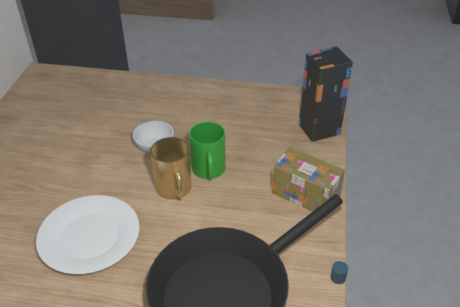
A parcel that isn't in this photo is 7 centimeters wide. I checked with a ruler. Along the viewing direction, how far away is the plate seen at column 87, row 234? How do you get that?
Actual size ≈ 19.1 cm
Opposite edges: (37, 251), (137, 218)
Size in pixels = √((137 − 37)² + (251 − 218)²) = 105 px
Focal length ≈ 540 px
Depth = focal length × actual size ÷ size in pixels = 540 × 19.1 ÷ 105 = 98.2 cm
